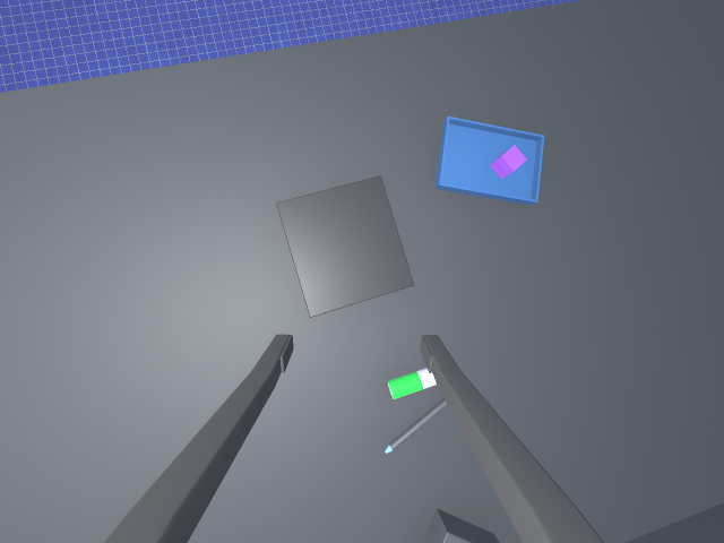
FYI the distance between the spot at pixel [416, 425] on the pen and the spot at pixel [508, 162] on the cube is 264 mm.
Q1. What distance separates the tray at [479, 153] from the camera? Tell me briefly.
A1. It's 264 mm away.

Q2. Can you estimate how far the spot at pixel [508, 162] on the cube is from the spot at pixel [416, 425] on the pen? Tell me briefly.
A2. 264 mm

